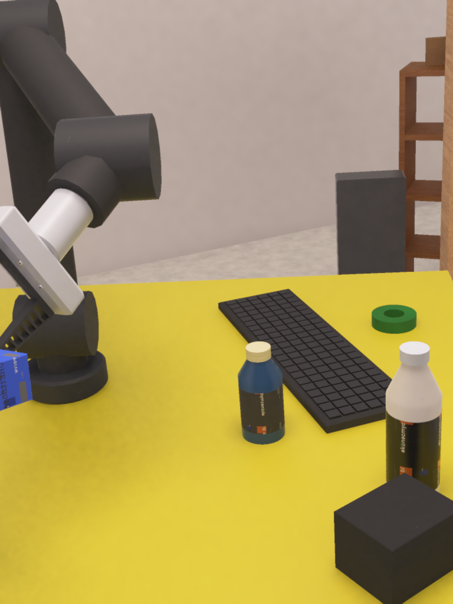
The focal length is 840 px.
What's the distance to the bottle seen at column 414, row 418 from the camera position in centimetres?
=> approx. 85.3 centimeters
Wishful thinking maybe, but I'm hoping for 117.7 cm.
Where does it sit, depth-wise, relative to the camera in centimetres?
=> approx. 85.3 centimeters
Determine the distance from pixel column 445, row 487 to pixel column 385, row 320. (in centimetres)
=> approx. 40.5 centimeters
